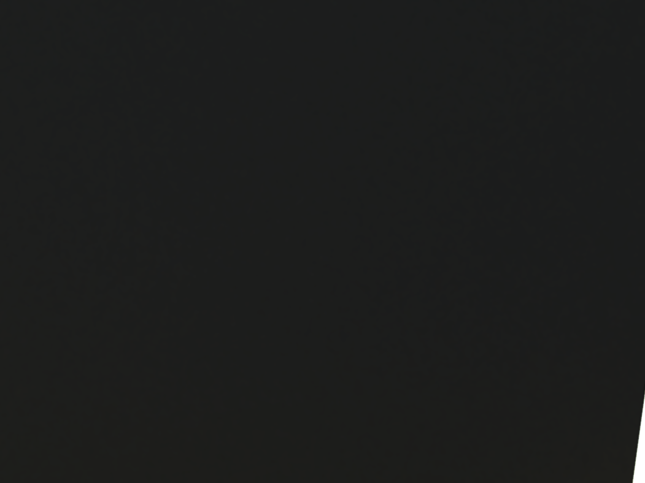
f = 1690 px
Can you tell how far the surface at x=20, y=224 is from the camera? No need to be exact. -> Approx. 24 inches
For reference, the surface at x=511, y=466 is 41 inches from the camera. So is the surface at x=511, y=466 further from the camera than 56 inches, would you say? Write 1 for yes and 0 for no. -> 0
